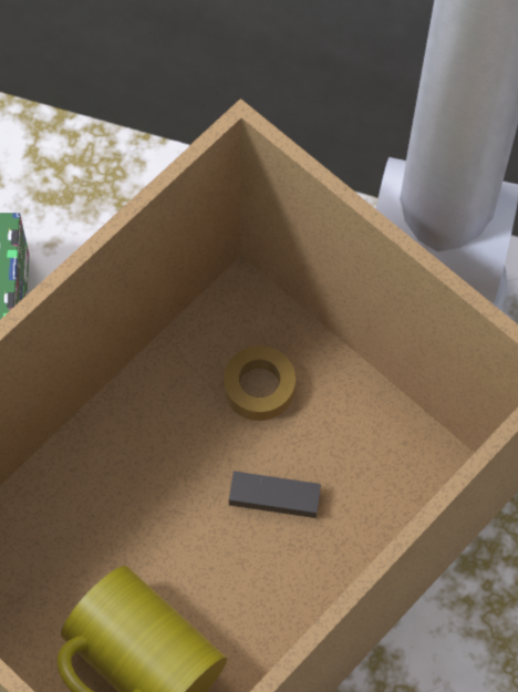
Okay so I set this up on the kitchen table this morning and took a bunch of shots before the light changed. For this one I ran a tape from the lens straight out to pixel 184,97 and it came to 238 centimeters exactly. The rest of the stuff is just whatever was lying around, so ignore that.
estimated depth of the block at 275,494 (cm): 197
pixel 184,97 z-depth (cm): 238
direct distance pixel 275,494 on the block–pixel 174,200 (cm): 34
